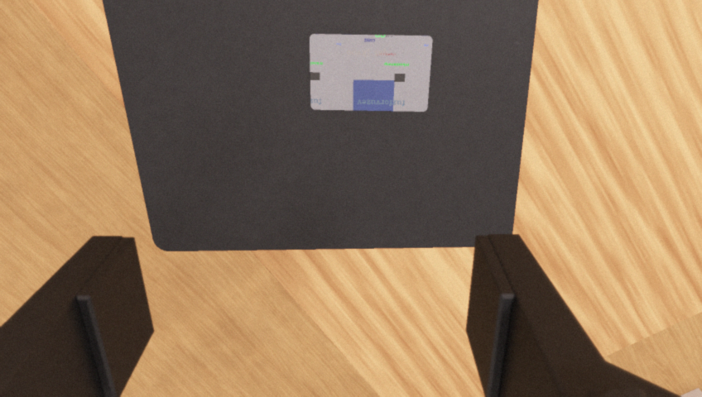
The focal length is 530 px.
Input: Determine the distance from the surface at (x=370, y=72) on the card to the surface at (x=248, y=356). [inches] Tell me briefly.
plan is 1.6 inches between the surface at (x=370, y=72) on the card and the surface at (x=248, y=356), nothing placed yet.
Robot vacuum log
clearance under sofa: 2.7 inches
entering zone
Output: About 53 inches, straight-line.
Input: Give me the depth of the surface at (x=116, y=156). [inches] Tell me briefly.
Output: Around 51.6 inches.
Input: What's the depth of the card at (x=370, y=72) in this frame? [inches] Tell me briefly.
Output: Maybe 15 inches.
